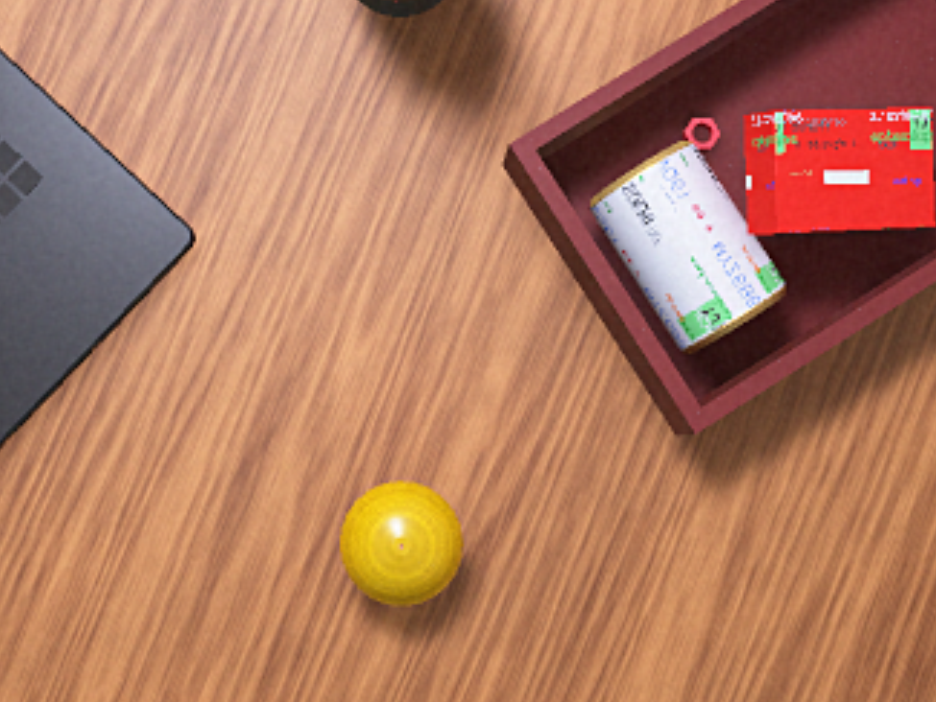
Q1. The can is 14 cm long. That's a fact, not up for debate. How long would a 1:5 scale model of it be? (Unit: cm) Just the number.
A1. 2.8

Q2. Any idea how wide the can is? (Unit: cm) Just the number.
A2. 9.1

